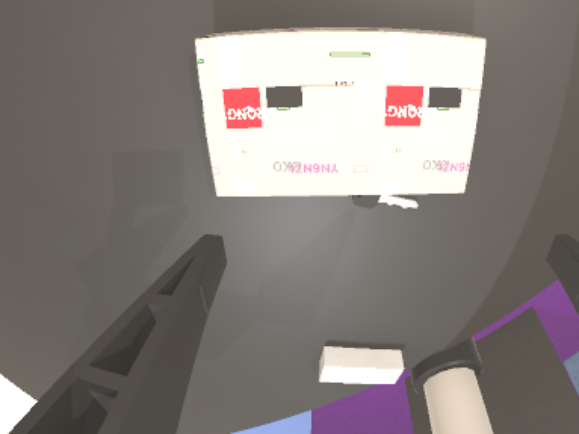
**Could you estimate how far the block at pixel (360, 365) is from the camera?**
approx. 334 millimetres

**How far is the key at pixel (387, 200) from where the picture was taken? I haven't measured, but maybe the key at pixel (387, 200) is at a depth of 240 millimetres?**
approx. 242 millimetres

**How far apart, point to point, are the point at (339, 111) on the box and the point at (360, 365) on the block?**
approx. 269 millimetres

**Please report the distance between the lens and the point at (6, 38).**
approx. 194 millimetres

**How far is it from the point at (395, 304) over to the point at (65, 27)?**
approx. 363 millimetres

